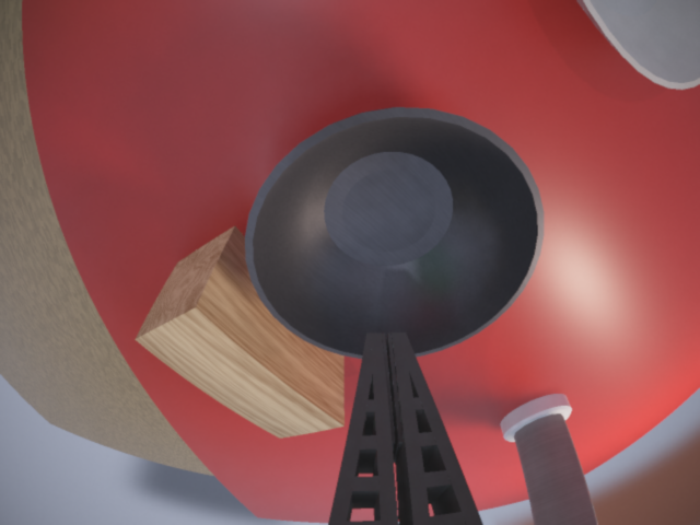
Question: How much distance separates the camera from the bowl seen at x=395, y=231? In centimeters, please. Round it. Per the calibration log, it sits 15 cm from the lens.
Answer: 15

